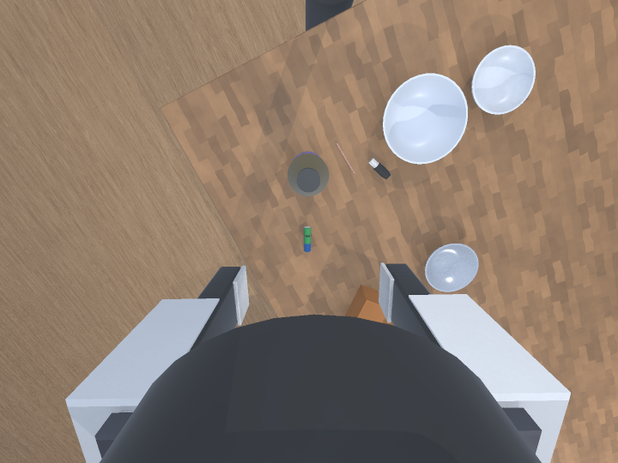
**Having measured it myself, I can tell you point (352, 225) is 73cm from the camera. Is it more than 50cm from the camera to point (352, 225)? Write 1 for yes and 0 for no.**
1

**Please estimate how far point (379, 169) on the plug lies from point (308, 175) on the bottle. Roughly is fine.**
27cm

